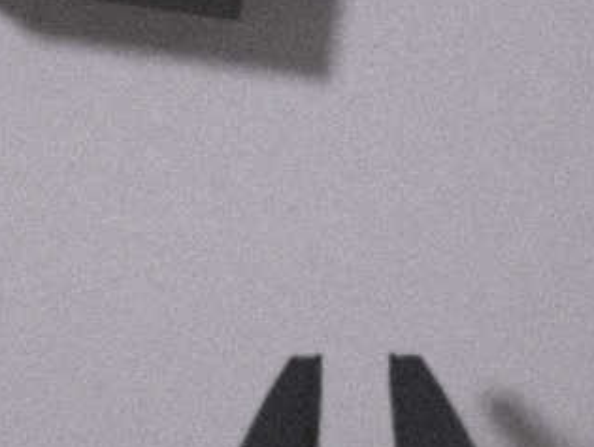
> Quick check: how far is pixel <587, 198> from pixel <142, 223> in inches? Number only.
4.2
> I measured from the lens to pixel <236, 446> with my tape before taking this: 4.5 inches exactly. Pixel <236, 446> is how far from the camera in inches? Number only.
4.5
